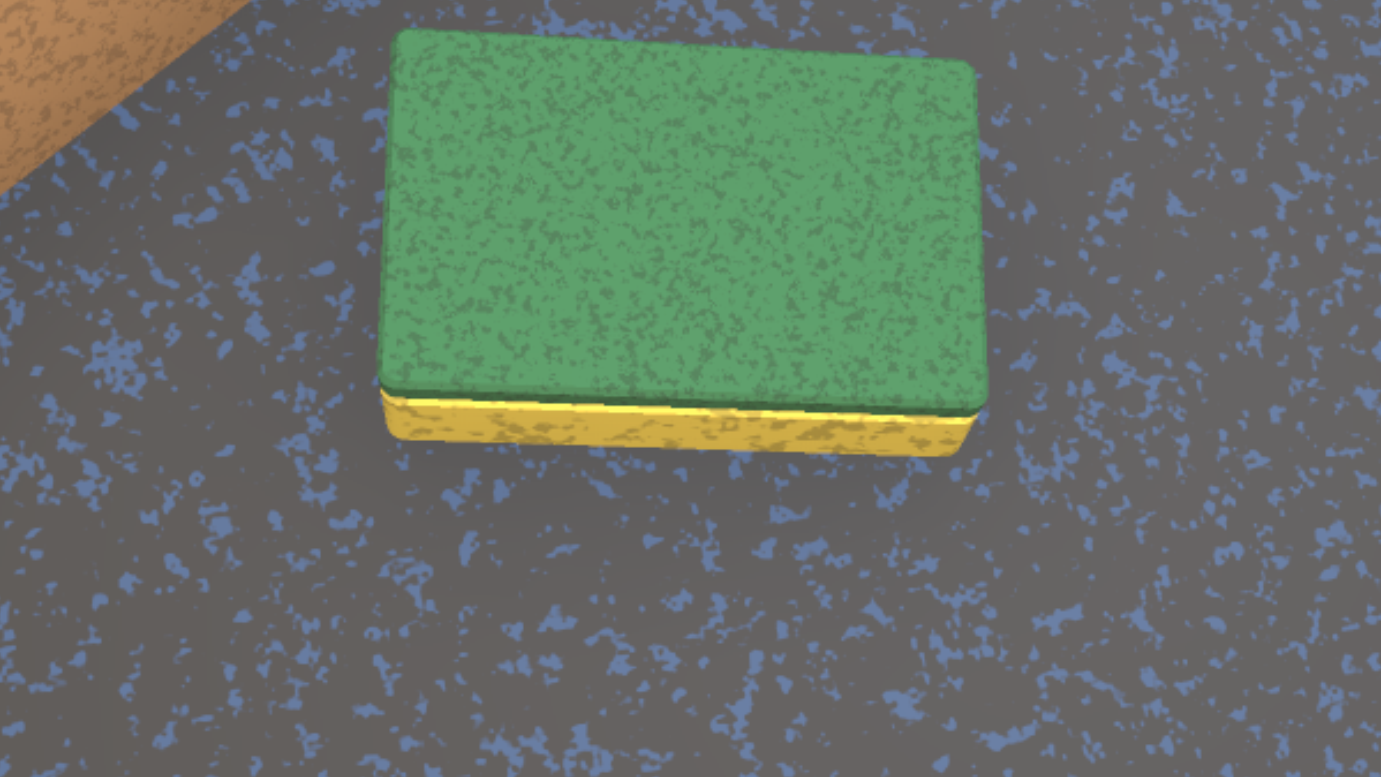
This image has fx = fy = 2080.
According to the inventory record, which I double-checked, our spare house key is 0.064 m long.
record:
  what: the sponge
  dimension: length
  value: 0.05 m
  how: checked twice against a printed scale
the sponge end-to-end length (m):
0.05
